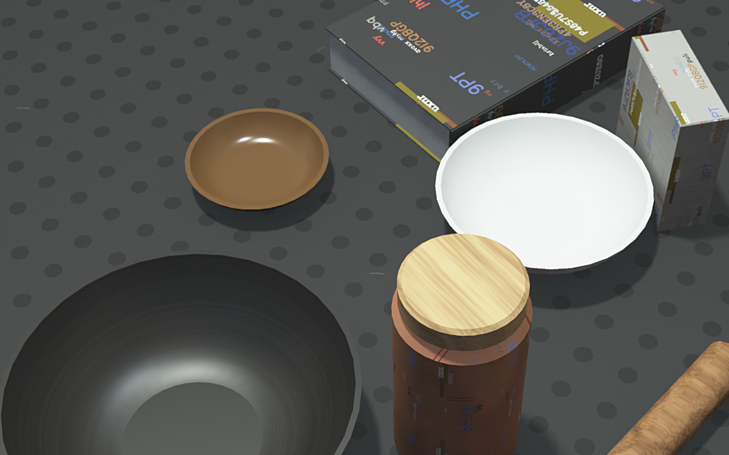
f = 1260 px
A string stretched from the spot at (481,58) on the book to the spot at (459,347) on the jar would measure 0.3 m.
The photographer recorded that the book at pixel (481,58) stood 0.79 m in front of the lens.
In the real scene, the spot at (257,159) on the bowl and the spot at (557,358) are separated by 0.229 m, point to point.
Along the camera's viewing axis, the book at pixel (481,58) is 0.79 m out.
